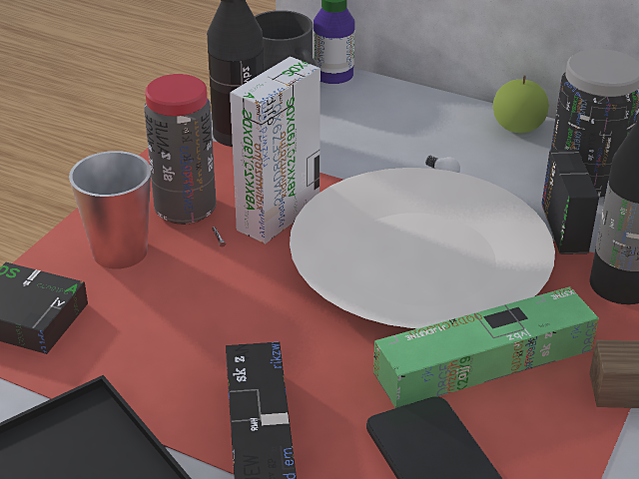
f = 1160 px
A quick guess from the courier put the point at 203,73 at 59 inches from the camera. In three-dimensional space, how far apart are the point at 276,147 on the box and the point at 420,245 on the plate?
approximately 6.9 inches

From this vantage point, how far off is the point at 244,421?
approximately 35.7 inches

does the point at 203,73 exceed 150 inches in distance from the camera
nope

